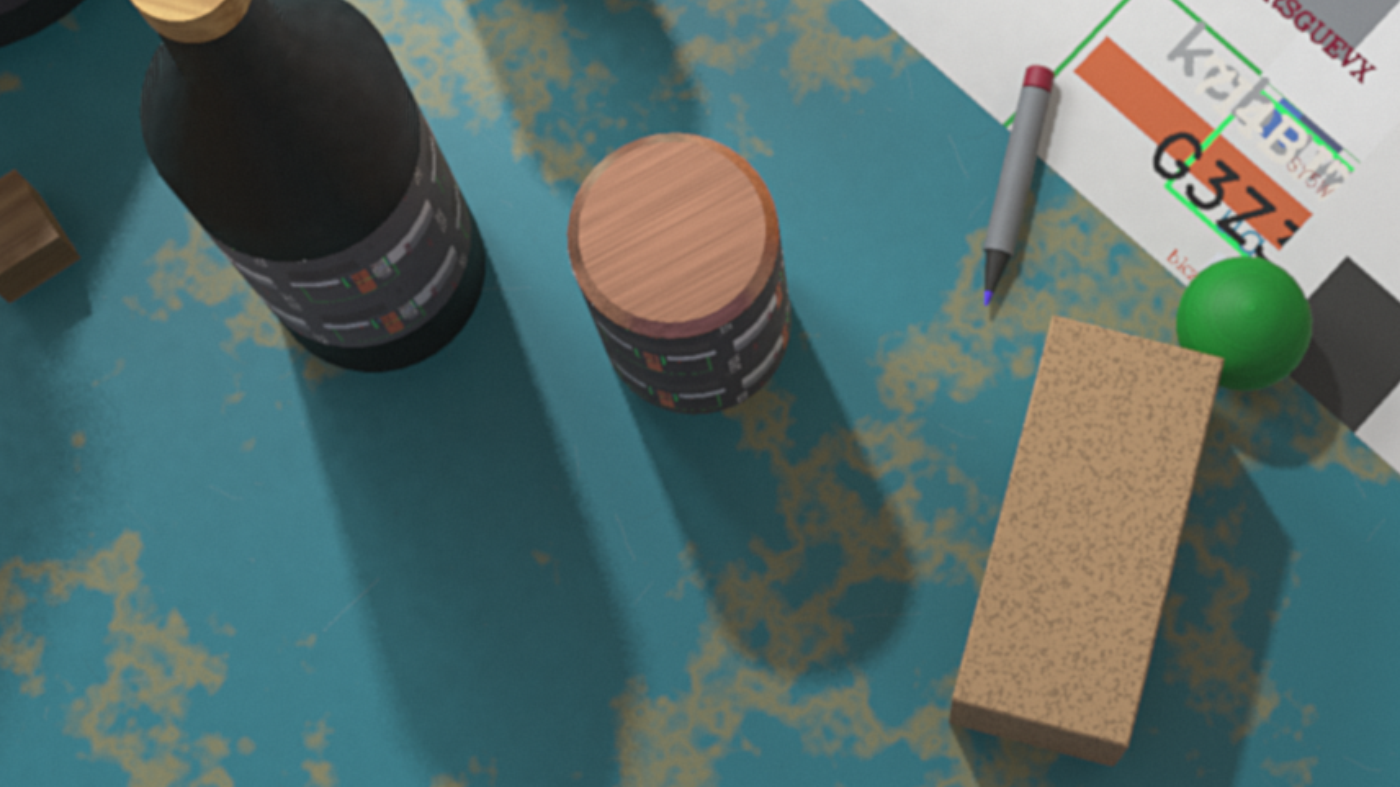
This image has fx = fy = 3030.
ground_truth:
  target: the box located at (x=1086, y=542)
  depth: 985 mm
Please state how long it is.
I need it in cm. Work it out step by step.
Distance from the camera = 98.5 cm (your figure)
Opposite edges: (1034, 744), (1139, 337)
Span in pixels = √((1139 − 1034)² + (744 − 337)²) = 420 px
Actual span = distance from the camera × span in pixels / focal length = 98.5 × 420 / 3030 = 13.7 cm
